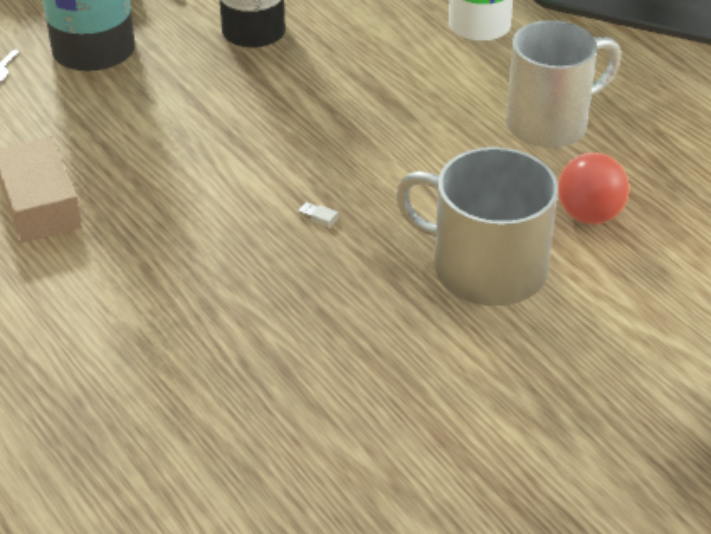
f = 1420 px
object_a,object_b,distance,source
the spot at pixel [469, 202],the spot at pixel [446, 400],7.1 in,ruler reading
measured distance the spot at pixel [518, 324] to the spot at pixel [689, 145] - 10.7 in
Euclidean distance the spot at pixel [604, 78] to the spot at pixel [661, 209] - 5.8 in
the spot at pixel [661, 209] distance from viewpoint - 45 in
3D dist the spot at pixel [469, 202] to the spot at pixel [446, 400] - 7.1 in
